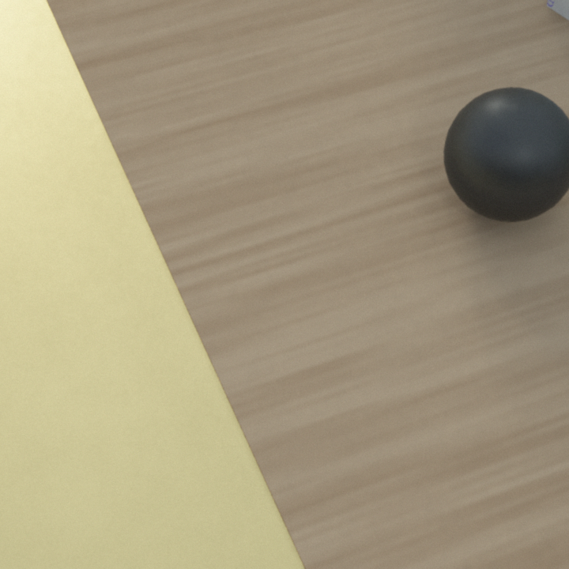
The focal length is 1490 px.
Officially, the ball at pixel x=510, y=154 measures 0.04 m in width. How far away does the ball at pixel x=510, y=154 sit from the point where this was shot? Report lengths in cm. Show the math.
Physical span = 4.0 cm (given)
Endpoints: (463, 107), (558, 201)
Span in the image = √((558 − 463)² + (201 − 107)²) = 134 px
Depth = focal length × physical span / span in the image = 1490 × 4.0 / 134 = 44.5 cm
